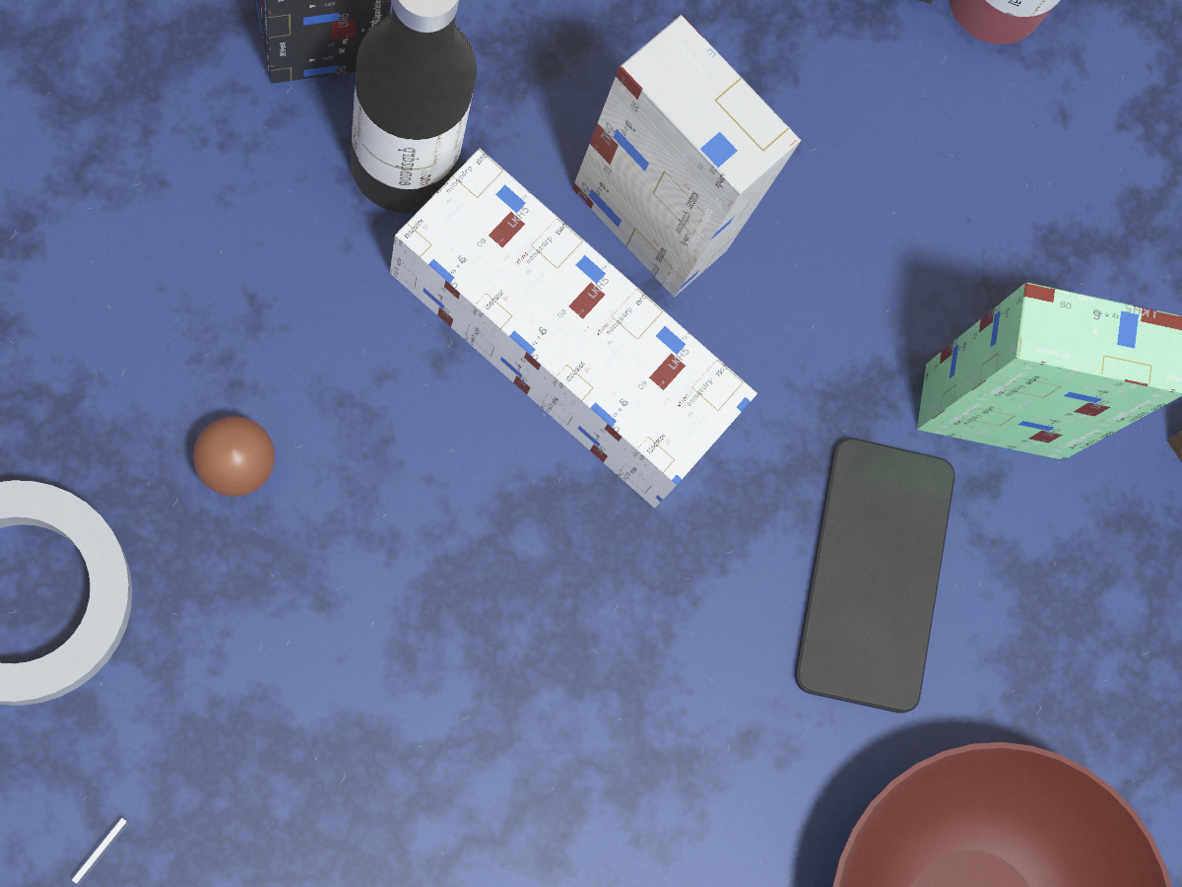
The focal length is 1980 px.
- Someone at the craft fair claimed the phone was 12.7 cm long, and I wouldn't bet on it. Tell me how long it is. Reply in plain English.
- around 14.6 cm
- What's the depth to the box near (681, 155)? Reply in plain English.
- Roughly 97.6 cm from the viewpoint.
